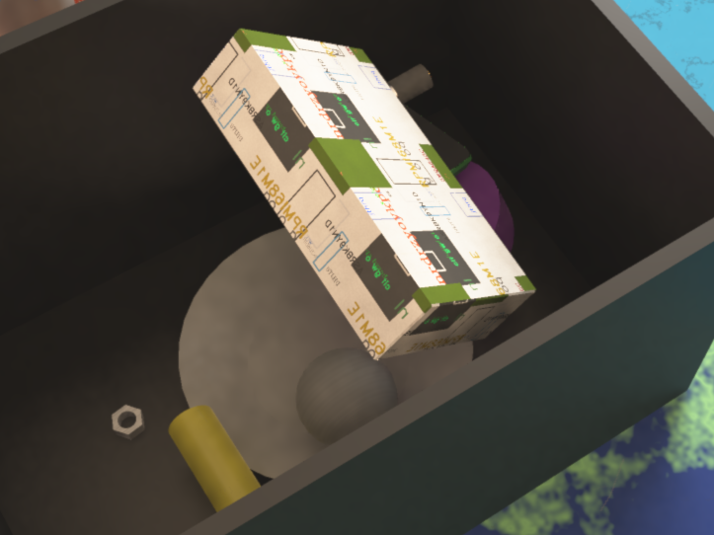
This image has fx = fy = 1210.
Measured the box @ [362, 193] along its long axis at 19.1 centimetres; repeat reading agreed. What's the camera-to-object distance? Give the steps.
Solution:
Physical size = 19.1 cm (your figure)
Edges: (241, 29), (467, 340)
Size in pixels = sqrt((467 - 241)**2 + (340 - 29)**2) = 384 px
Distance from the camera = focal length * physical size / size in pixels = 1210 * 19.1 / 384 = 60.2 cm
